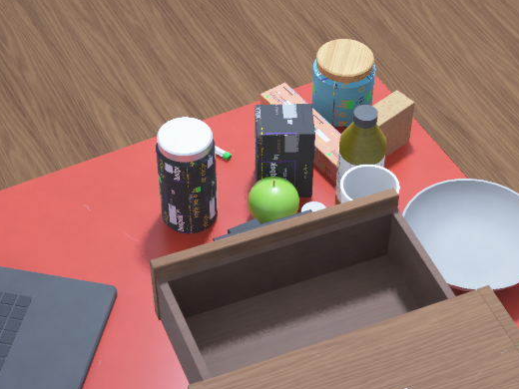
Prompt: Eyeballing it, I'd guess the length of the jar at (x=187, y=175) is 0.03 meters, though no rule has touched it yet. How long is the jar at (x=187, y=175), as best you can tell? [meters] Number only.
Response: 0.15

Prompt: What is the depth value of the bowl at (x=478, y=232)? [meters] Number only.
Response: 1.53

